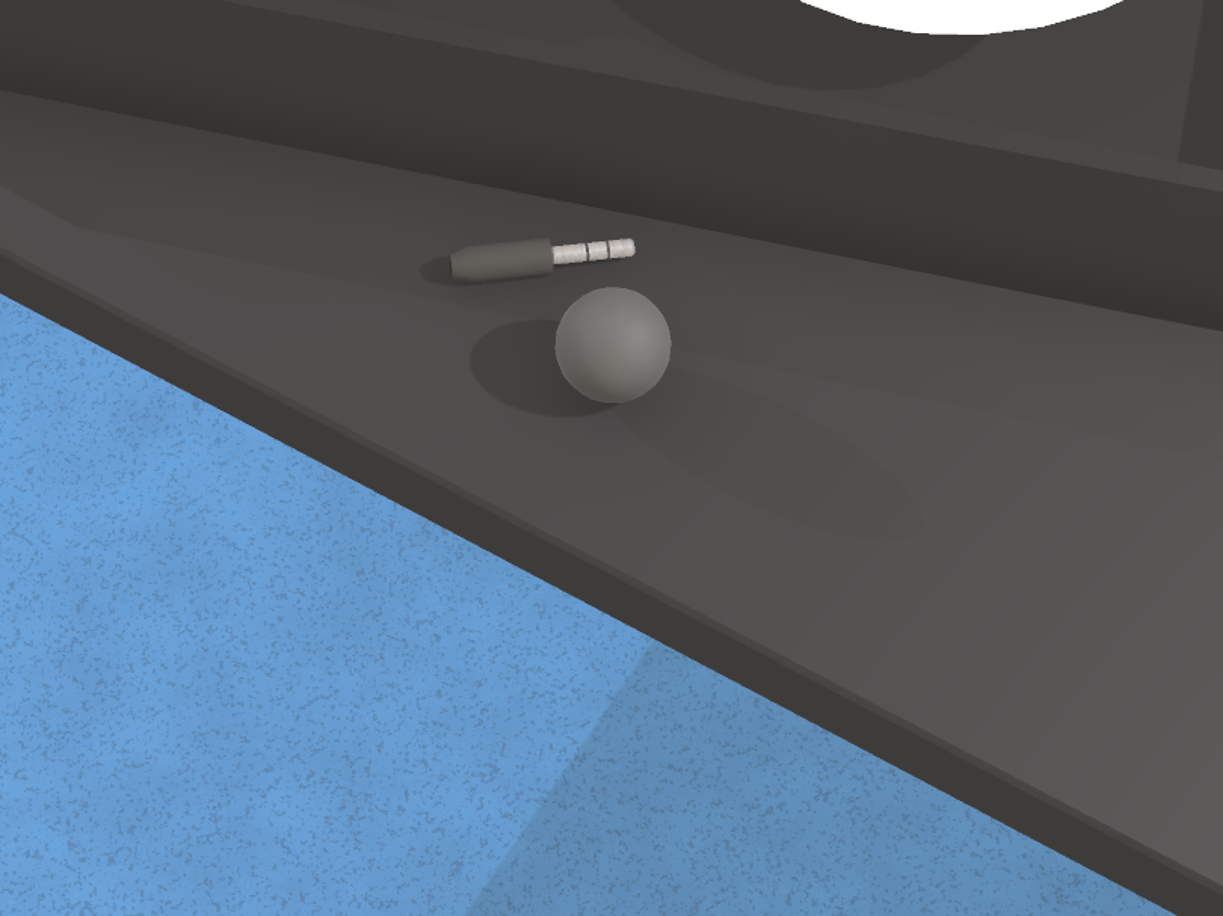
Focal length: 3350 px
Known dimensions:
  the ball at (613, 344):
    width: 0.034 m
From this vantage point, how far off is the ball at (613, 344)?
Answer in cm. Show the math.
True span = 3.4 cm (your figure)
Edges: (556, 344), (669, 344)
Span in the image = 669 - 556 = 113 px
Distance = focal length × true span / span in the image = 3350 × 3.4 / 113 = 100.8 cm
